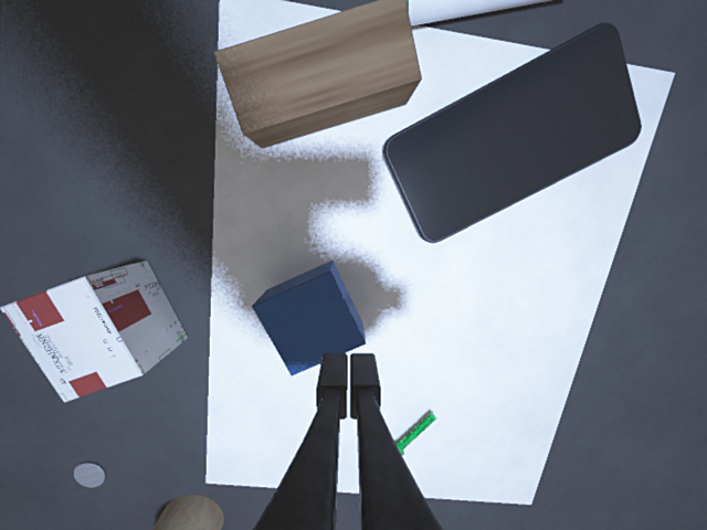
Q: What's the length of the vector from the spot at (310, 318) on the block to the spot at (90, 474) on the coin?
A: 23.2 cm
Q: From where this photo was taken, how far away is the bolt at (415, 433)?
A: 20.7 cm
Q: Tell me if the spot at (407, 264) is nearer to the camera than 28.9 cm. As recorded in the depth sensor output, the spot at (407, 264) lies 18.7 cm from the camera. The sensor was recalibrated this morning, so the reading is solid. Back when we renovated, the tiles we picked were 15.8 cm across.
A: yes
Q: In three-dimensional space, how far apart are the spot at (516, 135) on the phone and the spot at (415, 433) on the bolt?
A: 22.1 cm
